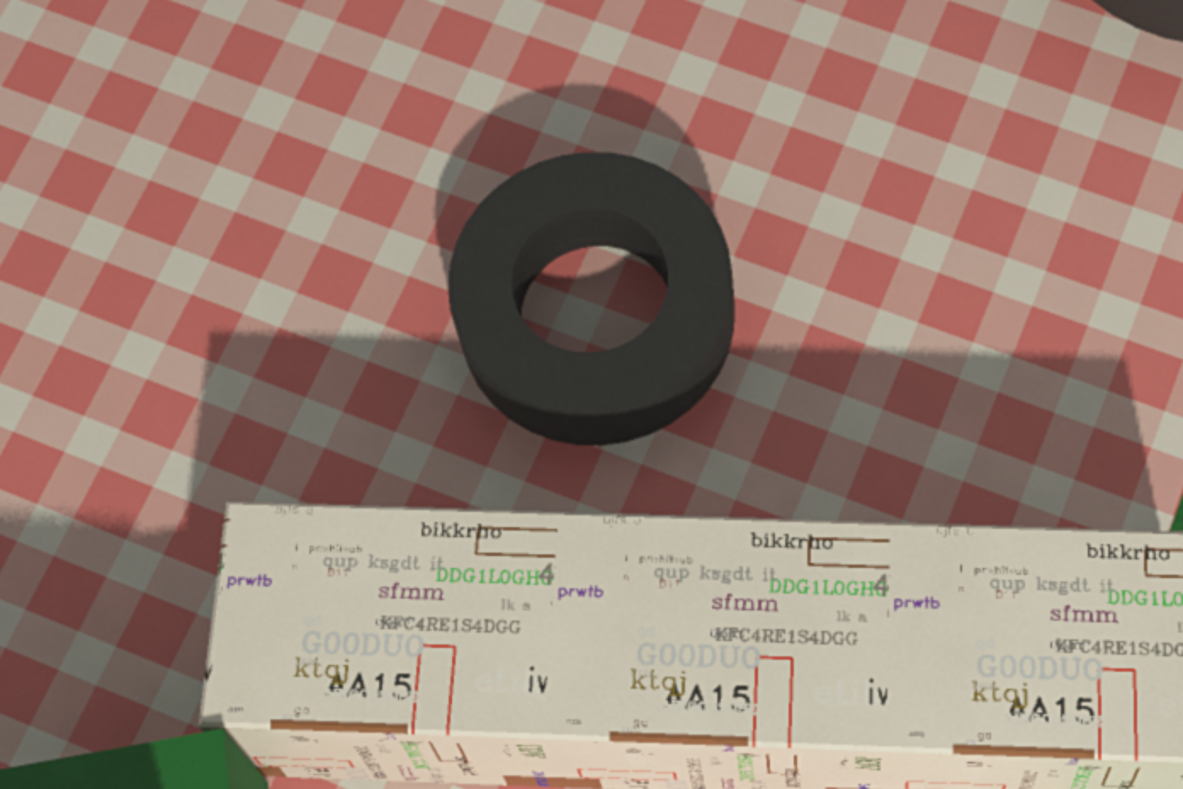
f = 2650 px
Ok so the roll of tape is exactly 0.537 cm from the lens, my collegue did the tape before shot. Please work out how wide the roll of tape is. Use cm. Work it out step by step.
0.537 cm can't be right, so I'll go by the picture.
Distance from the camera ≈ 53.7 cm
Edges: (462, 342), (728, 253)
Size in the image = √((728 − 462)² + (342 − 253)²) = 280 px
Physical size = distance from the camera × size in the image / focal length = 53.7 × 280 / 2650 = 5.7 cm
